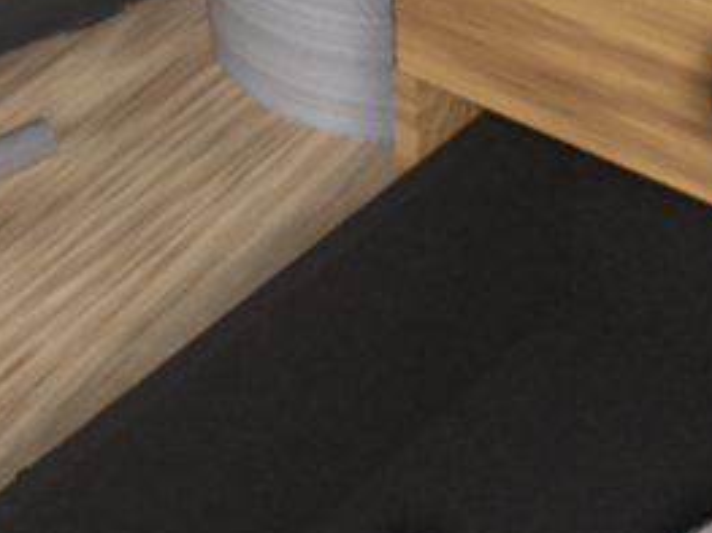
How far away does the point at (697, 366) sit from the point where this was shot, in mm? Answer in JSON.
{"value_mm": 607}
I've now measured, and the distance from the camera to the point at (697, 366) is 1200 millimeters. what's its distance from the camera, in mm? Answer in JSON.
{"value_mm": 1200}
